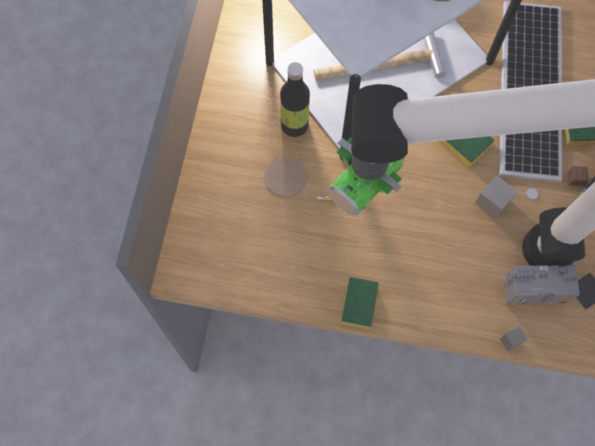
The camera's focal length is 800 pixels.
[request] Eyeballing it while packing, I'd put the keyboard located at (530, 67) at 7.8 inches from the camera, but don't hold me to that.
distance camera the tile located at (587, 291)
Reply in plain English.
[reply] 63.1 inches, roughly.
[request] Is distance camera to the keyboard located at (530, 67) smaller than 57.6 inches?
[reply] no
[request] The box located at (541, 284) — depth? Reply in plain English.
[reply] 60.5 inches.
